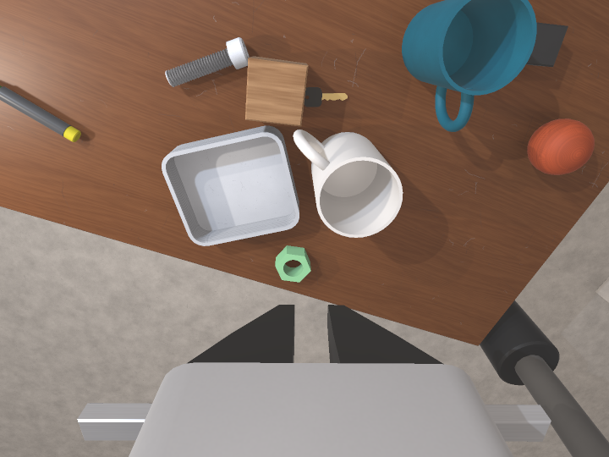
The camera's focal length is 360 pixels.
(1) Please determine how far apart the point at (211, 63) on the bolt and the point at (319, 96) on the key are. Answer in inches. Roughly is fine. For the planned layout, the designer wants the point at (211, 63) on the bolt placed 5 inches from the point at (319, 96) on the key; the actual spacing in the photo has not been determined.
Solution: 4
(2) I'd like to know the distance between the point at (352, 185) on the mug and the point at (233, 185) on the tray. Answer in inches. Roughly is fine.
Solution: 5
